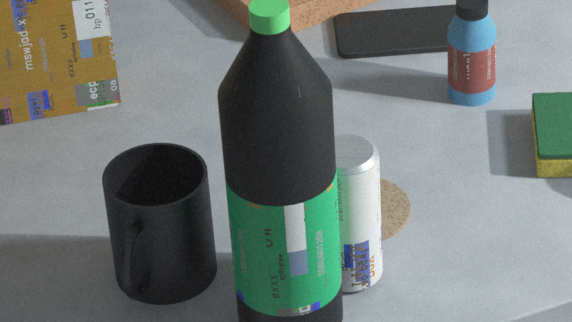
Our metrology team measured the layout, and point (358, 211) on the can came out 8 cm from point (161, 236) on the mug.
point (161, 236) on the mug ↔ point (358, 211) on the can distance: 8 cm
